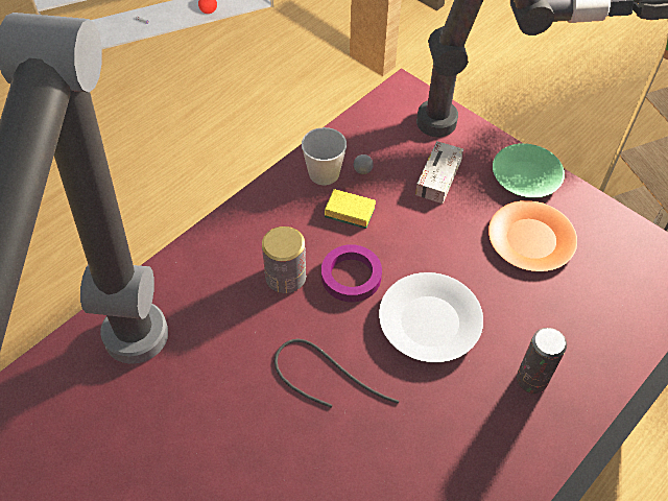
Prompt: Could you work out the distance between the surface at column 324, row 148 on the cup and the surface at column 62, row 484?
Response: 779 millimeters

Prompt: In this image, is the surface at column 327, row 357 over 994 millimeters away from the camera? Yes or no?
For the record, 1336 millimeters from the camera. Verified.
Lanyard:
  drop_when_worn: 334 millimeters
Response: yes

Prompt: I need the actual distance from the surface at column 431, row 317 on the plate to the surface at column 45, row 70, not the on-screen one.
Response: 775 millimeters

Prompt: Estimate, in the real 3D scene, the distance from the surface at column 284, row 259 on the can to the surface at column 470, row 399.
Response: 386 millimeters

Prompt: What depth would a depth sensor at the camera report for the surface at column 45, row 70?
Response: 881 millimeters

